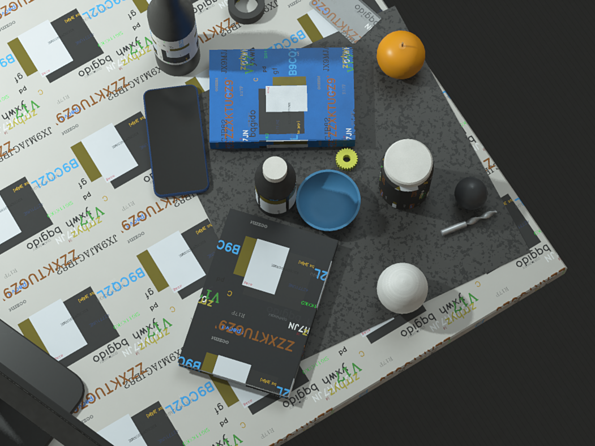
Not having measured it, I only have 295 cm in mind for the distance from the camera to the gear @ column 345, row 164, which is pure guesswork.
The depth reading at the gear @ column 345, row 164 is 222 cm.
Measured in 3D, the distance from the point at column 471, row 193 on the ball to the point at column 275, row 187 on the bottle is 25 cm.
